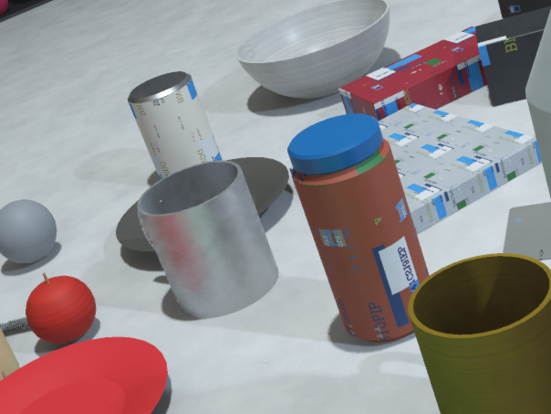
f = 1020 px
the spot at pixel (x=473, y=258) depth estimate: 23 inches
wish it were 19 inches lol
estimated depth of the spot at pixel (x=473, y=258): 23 inches
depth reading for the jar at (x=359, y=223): 27 inches
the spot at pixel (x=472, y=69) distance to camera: 42 inches
